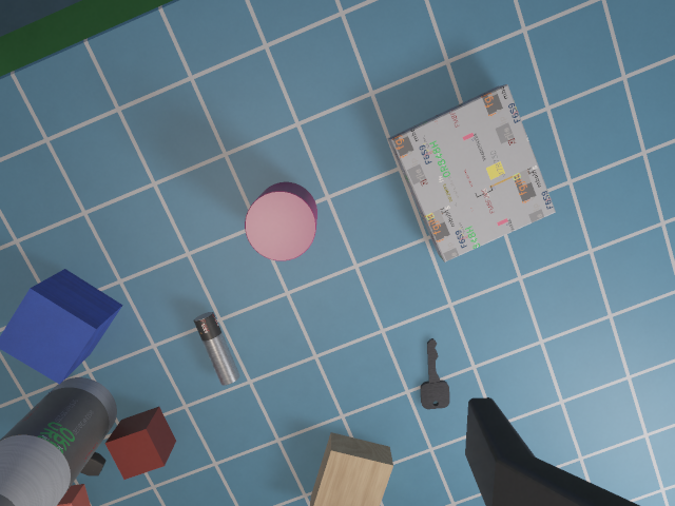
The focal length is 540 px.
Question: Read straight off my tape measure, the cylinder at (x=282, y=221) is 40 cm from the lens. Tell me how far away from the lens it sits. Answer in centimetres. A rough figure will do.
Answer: 40 cm

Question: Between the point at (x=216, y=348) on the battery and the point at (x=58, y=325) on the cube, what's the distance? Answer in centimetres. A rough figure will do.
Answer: 12 cm

